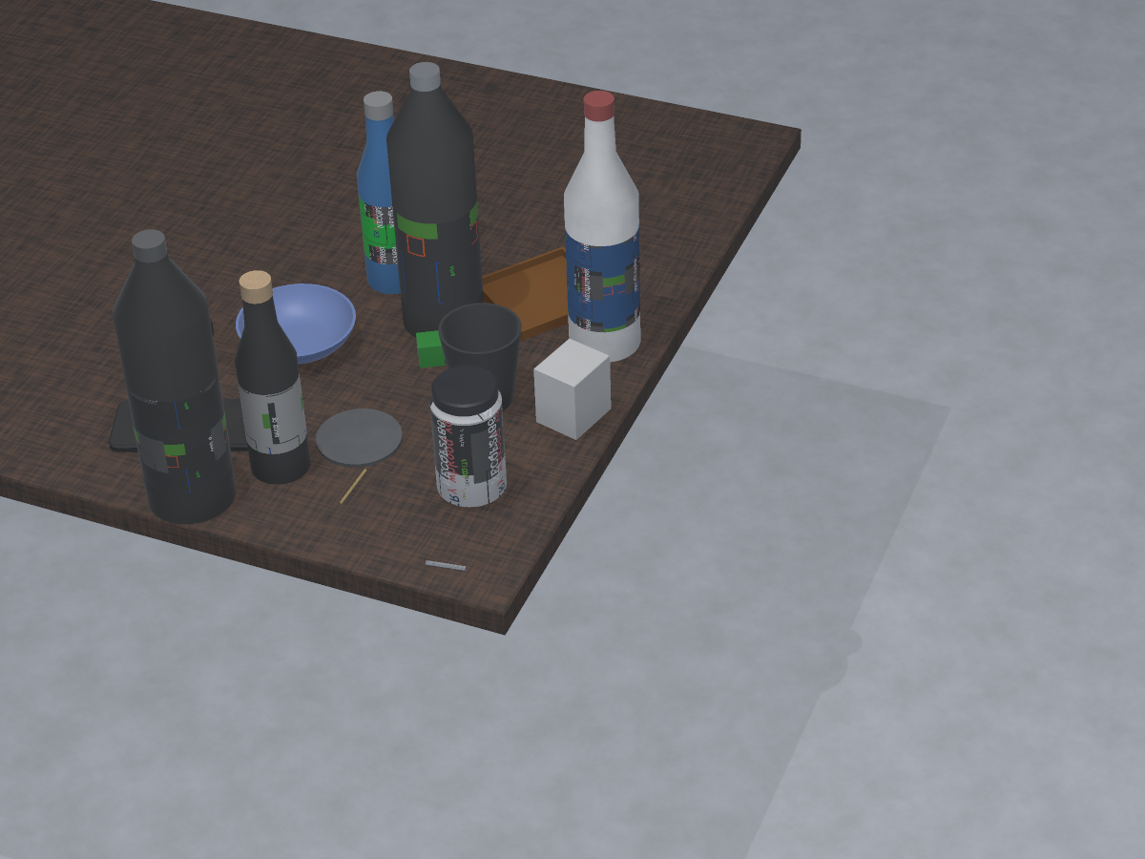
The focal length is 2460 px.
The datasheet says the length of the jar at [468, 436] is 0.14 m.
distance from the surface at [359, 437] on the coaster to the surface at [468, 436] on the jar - 0.18 m
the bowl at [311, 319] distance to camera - 2.6 m
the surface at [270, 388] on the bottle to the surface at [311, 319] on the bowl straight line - 0.28 m
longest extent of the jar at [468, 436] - 0.14 m
